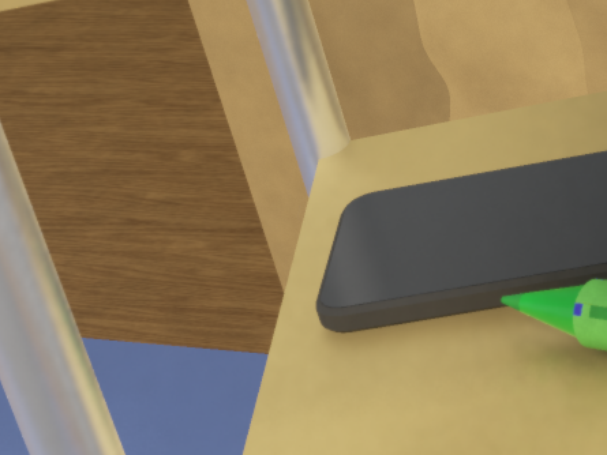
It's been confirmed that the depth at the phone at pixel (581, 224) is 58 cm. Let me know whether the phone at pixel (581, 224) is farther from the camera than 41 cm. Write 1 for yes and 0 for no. 1
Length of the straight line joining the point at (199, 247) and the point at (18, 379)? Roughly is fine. approx. 235 cm
